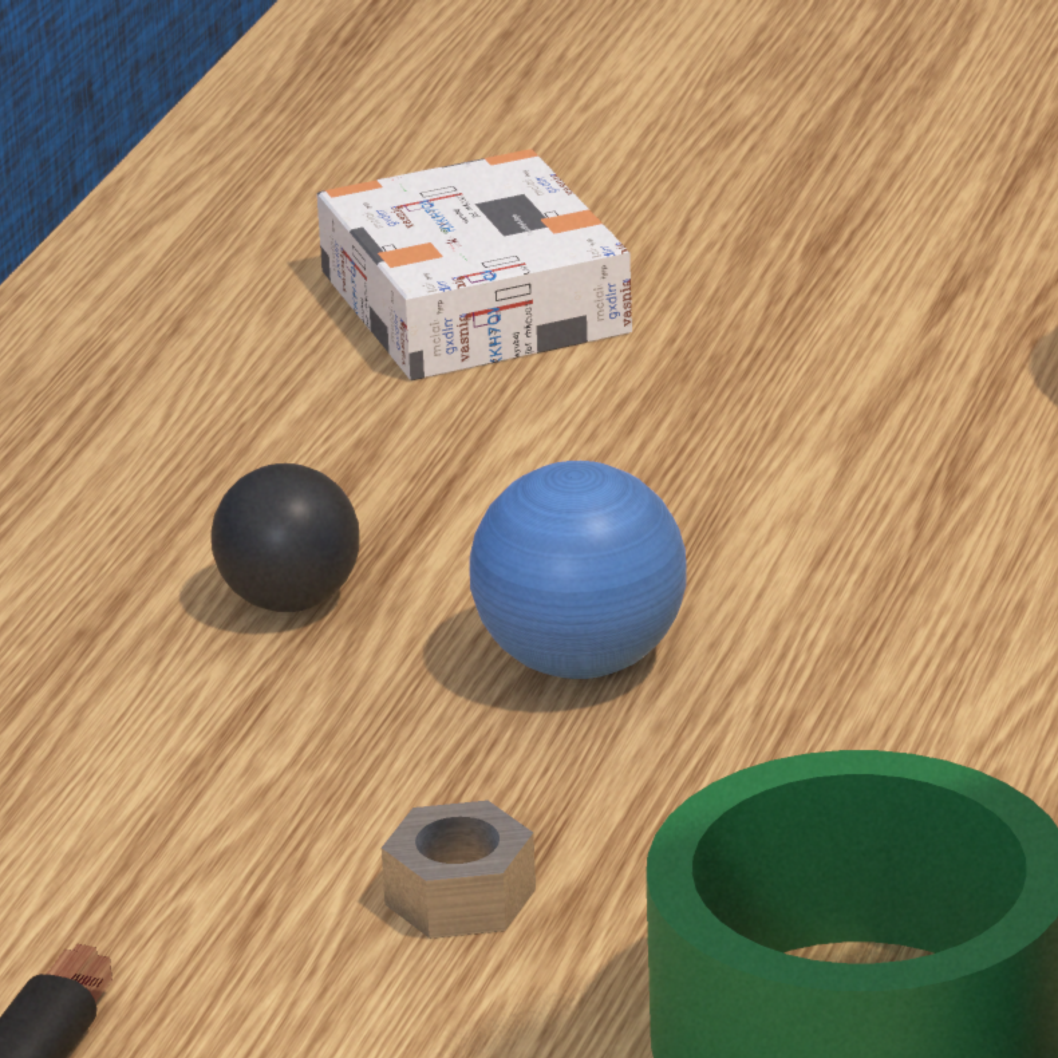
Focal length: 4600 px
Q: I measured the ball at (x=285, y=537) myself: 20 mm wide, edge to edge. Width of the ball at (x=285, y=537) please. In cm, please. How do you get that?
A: Physical span: about 2.0 cm (as stated)
Answer: 2.0 cm
